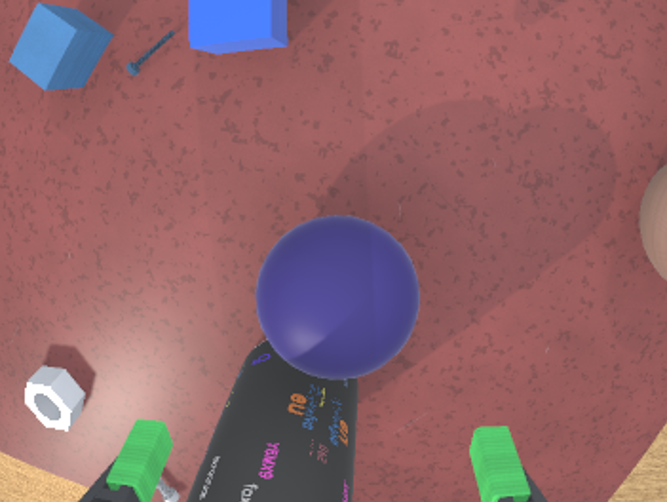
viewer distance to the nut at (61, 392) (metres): 0.235
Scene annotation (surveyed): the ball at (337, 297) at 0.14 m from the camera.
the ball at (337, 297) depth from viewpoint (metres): 0.14
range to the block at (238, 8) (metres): 0.139
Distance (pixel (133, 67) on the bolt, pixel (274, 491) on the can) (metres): 0.184
